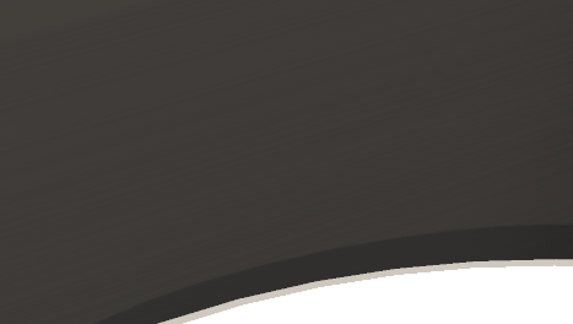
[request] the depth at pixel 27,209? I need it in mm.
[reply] Around 234 millimeters.
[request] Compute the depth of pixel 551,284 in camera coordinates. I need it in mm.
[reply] It's 205 millimeters away.
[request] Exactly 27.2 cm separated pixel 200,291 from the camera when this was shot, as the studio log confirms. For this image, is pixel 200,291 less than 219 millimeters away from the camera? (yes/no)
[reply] No
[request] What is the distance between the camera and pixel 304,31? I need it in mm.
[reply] The camera is 230 millimeters from pixel 304,31.
